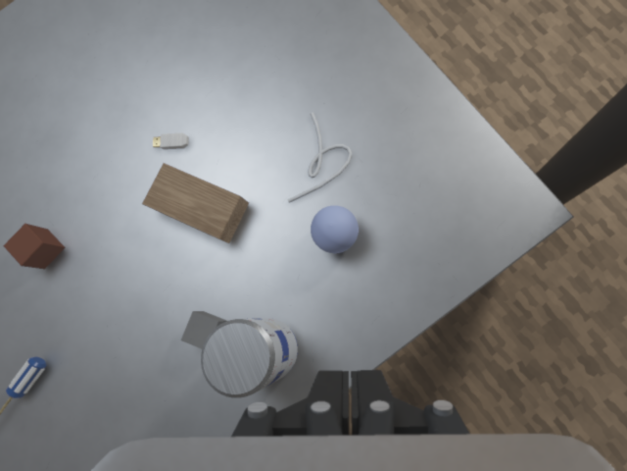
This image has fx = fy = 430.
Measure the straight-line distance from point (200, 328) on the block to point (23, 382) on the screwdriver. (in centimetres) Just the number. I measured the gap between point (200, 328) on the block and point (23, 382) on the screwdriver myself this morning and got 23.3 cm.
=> 23.3
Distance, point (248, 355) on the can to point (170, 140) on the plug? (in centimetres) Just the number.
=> 32.1
